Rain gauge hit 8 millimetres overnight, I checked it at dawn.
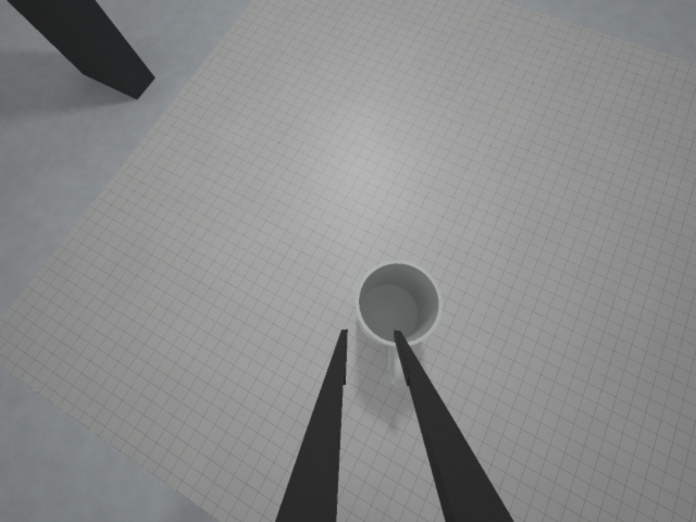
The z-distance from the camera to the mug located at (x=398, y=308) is 356 millimetres.
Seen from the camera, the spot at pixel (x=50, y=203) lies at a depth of 1381 millimetres.
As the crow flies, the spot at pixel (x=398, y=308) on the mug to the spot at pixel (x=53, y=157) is 1894 millimetres.
